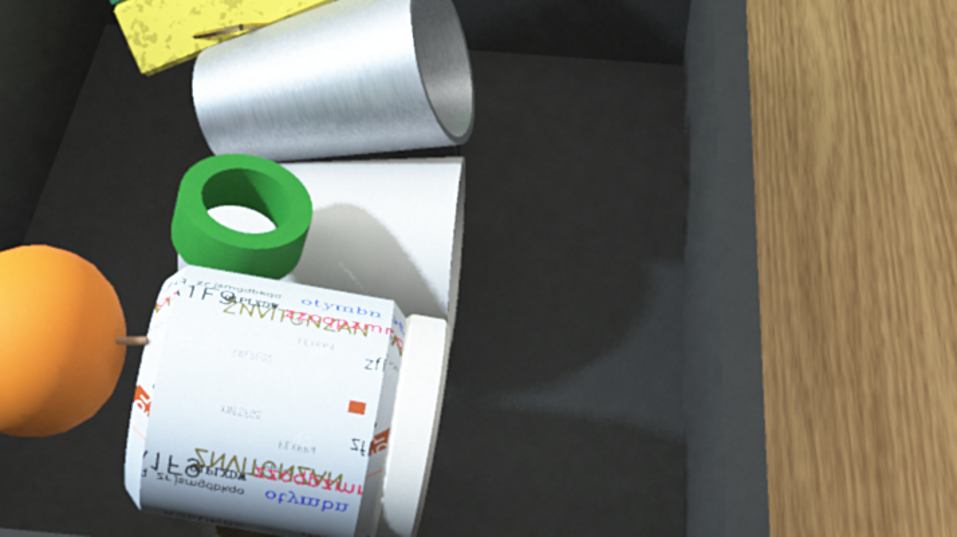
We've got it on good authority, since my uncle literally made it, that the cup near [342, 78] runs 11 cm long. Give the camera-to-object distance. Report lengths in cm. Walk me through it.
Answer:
True span = 11.0 cm (from the question)
Edges: (207, 141), (467, 47)
Apparent span = sqrt((467 - 207)**2 + (141 - 47)**2) = 276 px
Focal length ~ 1830 px
Distance from the camera = focal length * true span / apparent span = 1830 * 11.0 / 276 = 72.9 cm
